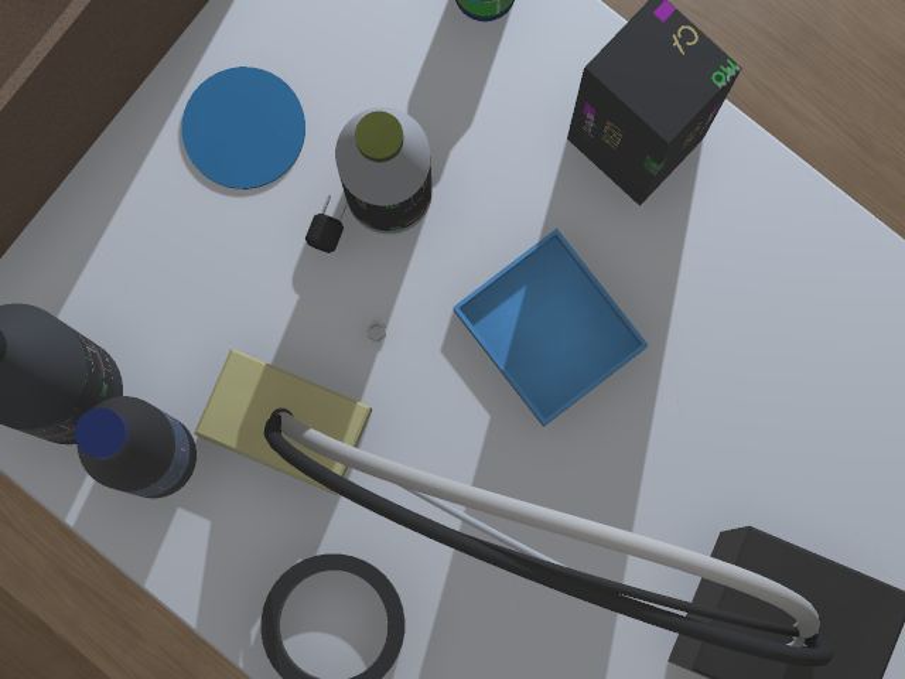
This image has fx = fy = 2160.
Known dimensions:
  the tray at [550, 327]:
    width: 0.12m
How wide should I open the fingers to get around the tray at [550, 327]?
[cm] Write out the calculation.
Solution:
Actual size: about 12.0 cm, as given
There's nothing to calculate: the width is 12.0 cm.
